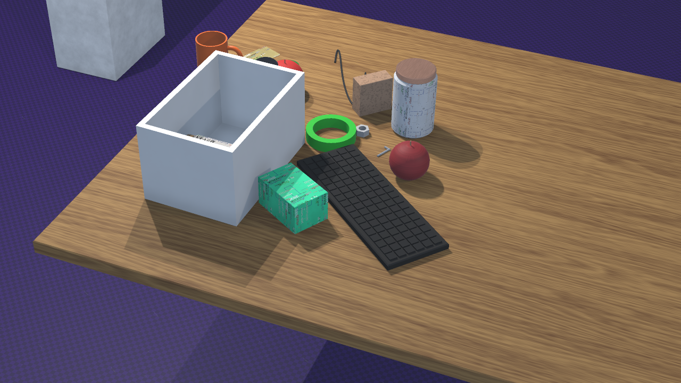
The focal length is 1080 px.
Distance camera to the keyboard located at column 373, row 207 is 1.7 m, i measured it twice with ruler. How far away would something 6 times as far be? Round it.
10.2 m

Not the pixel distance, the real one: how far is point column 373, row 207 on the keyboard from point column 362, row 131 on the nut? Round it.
0.2 m

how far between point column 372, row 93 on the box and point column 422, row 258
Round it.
0.4 m

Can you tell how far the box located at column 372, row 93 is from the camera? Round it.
1.9 m

